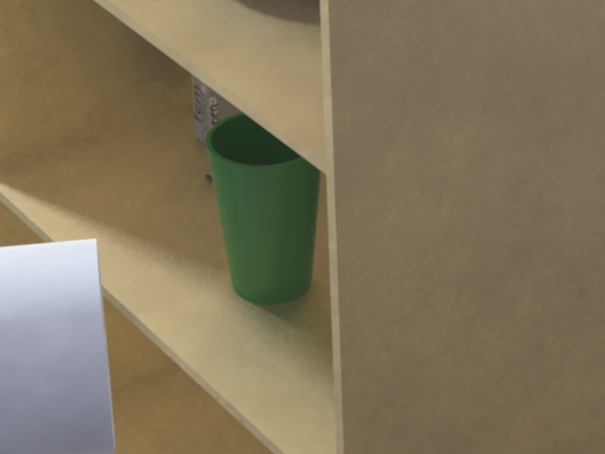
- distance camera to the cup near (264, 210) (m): 1.4
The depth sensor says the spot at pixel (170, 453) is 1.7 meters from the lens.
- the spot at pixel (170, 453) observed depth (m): 1.7
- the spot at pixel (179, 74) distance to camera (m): 1.7
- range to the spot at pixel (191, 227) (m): 1.6
